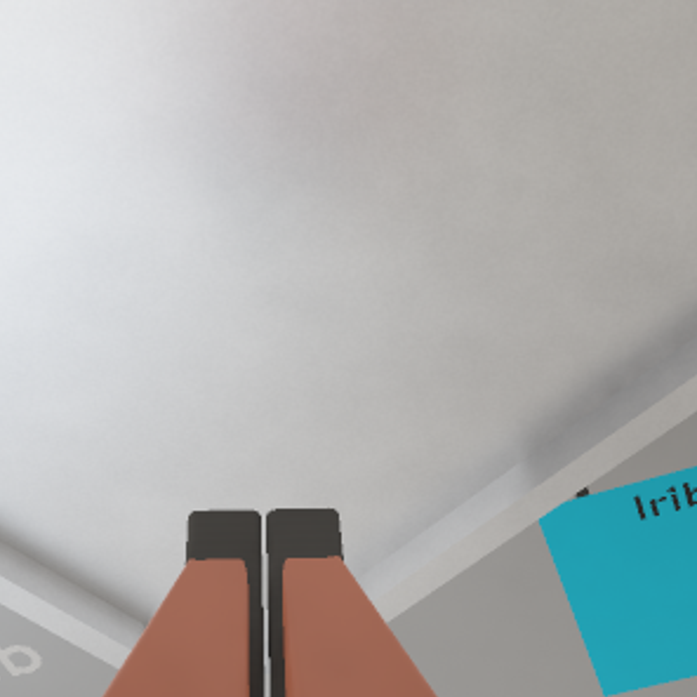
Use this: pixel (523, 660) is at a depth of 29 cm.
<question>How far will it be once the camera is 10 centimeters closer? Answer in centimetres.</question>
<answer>19 centimeters</answer>
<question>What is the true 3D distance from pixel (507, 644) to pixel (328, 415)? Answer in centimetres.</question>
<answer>9 centimeters</answer>
